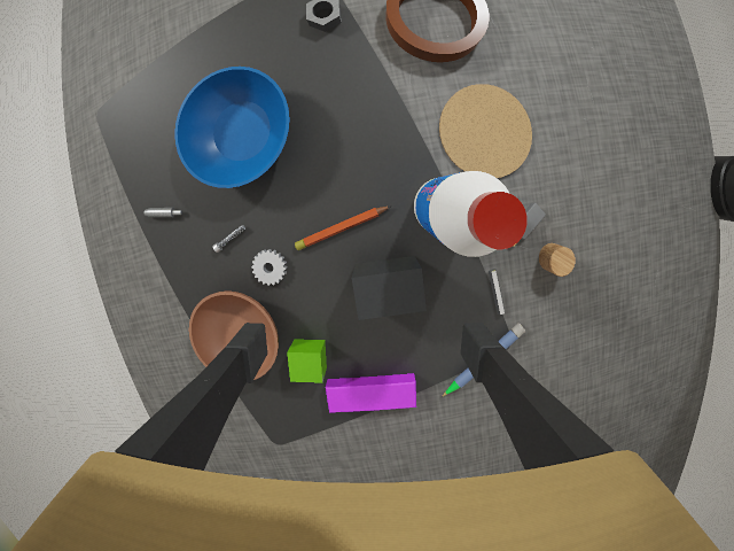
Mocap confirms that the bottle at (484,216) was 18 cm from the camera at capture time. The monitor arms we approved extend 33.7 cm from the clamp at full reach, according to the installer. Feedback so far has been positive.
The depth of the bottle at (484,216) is 18 cm.
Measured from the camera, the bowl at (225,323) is 37.9 cm away.
